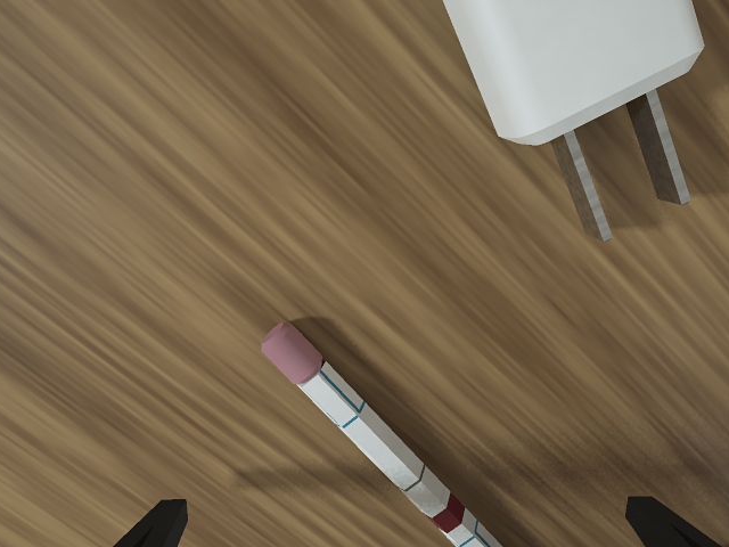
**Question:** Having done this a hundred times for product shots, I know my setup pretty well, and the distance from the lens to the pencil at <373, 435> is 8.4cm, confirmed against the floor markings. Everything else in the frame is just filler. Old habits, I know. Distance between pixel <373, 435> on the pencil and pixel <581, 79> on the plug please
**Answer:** About 5.9cm.

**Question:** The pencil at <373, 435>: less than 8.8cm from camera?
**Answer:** Yep.

